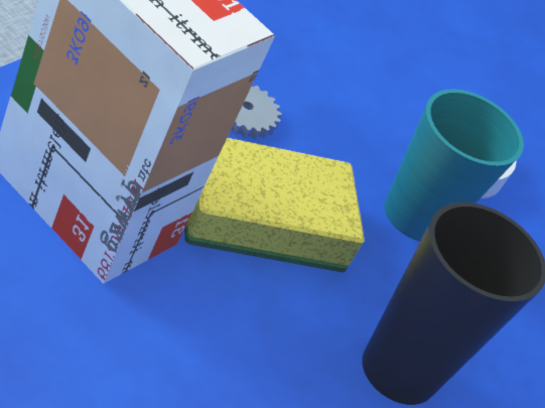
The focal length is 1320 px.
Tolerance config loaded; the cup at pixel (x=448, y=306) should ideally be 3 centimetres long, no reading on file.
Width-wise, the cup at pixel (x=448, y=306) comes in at 5.8 centimetres.
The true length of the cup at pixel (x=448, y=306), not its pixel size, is 12.1 centimetres.
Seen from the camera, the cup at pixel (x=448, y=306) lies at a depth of 68.8 centimetres.
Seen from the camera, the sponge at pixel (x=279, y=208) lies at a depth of 78.8 centimetres.
